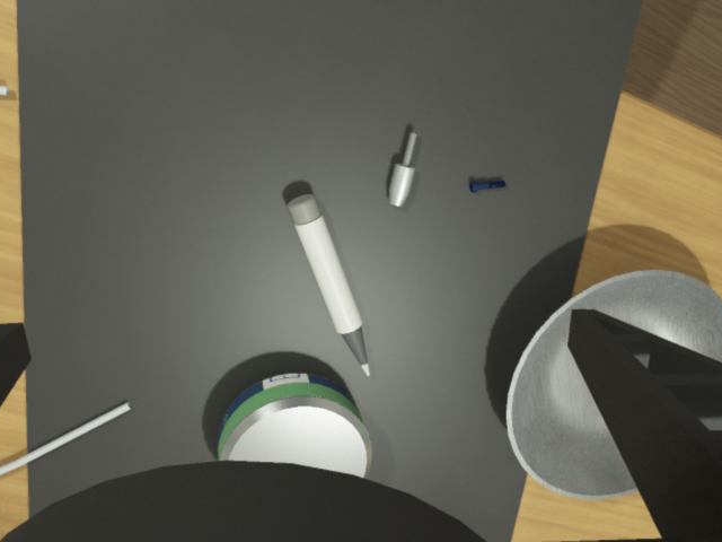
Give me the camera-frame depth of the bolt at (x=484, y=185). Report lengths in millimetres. 370 mm
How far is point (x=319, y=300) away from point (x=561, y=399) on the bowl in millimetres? 173 mm
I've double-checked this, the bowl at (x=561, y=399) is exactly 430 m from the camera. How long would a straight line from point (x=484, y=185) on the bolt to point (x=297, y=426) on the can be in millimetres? 165 mm
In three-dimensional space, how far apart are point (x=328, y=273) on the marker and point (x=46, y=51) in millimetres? 169 mm
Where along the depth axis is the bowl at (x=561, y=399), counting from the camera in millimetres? 430 m can't be right. It looks like about 431 mm.
